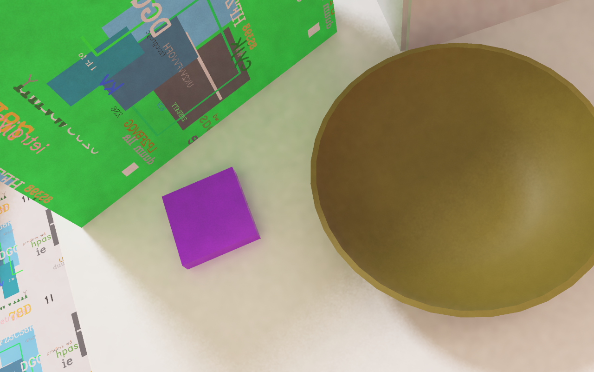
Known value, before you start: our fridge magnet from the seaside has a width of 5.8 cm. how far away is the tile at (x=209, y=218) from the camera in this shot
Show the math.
Physical size ≈ 4.8 cm
Edges: (172, 233), (247, 202)
Size in pixels = √((247 - 172)² + (233 - 202)²) = 81 px
Focal length ≈ 510 px
Depth = focal length · physical size / size in pixels = 510 · 4.8 / 81 = 30.2 cm
